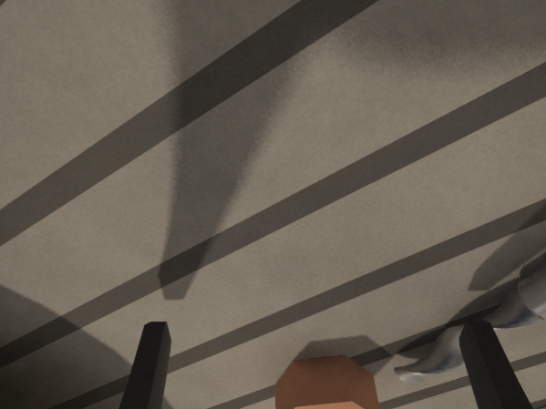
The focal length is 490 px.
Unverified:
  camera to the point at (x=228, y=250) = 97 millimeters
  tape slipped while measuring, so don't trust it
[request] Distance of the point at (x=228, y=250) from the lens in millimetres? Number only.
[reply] 106
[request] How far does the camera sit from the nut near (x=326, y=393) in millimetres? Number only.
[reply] 129
